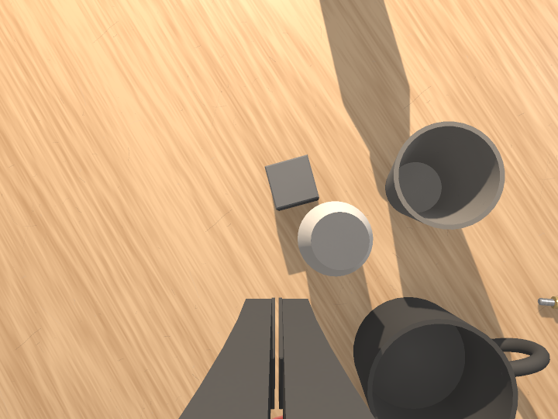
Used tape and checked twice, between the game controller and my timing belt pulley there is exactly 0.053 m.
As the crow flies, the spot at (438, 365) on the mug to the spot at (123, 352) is 0.26 m.
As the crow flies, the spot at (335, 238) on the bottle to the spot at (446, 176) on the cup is 0.156 m.
